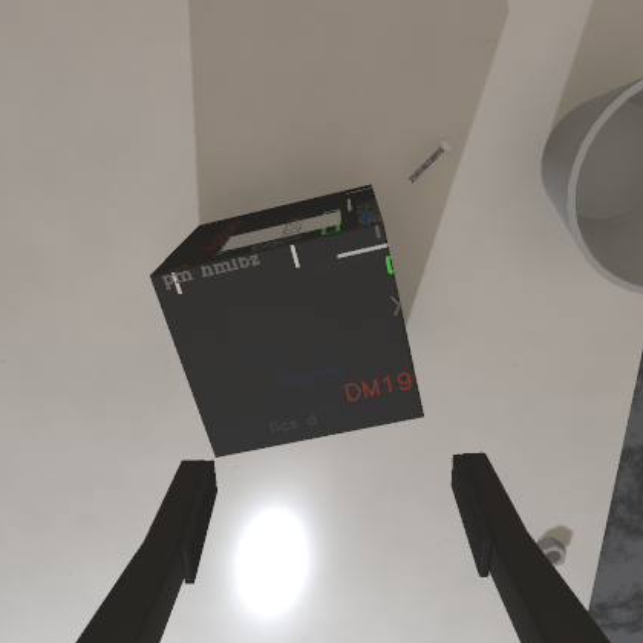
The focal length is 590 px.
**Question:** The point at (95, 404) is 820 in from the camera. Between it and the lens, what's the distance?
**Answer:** 820 in can't be right. It looks like about 14 in.

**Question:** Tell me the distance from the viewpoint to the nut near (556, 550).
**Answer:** 15 in

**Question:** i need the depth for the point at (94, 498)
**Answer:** 15 in

